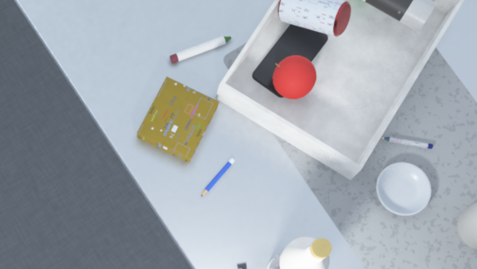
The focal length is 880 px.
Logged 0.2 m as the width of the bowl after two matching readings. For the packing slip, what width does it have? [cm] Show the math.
Physical span ≈ 20.0 cm (as stated)
There's nothing to calculate: the width is 20.0 cm.
